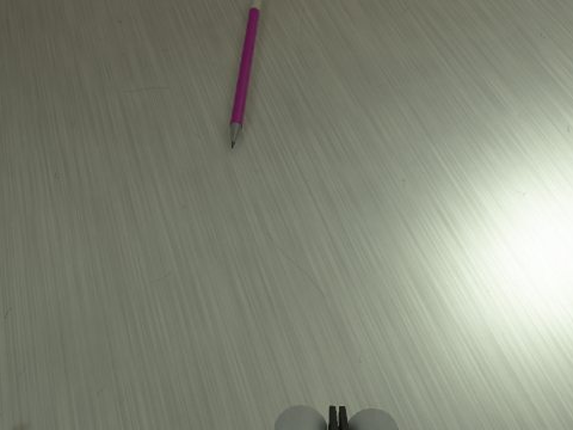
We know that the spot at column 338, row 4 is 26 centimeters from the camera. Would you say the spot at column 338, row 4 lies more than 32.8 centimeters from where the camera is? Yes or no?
No.
